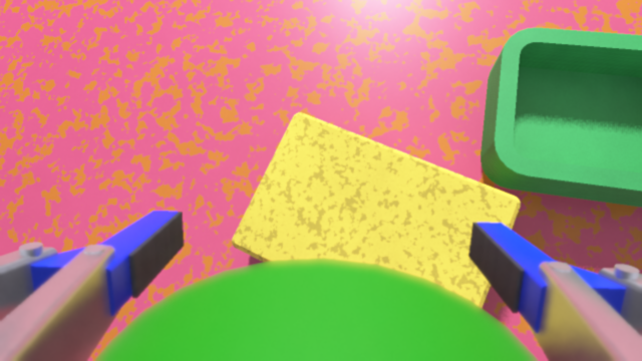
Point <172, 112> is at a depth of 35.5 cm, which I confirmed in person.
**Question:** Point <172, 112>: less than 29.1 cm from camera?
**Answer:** no

